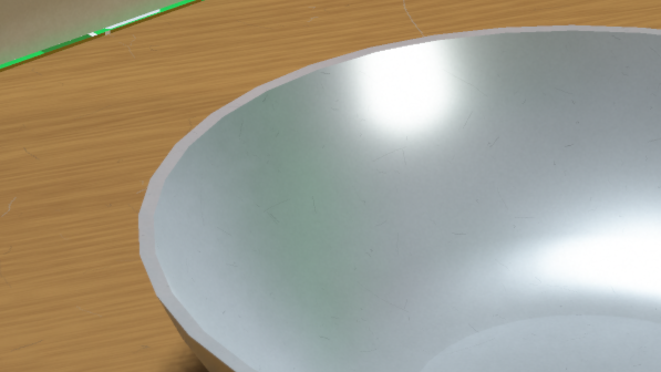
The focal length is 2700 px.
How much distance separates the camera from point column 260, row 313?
55 cm

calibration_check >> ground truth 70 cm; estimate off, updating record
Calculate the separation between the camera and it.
70 cm

